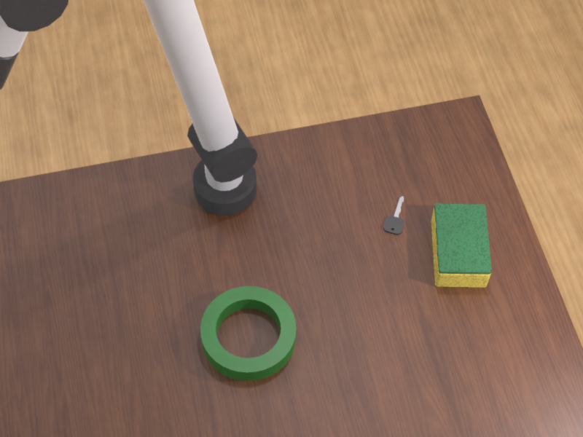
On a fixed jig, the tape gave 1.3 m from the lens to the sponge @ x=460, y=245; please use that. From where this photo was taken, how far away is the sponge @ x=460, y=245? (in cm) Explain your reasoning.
Depth = 130.0 cm (given)
So the depth is 130.0 cm.
